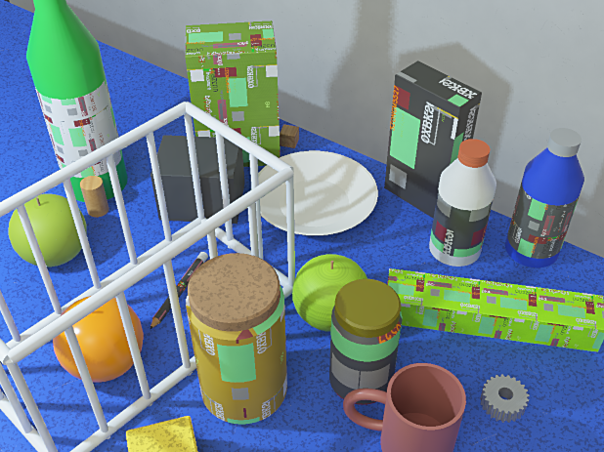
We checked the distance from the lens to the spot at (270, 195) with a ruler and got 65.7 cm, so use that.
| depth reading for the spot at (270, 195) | 65.7 cm. |
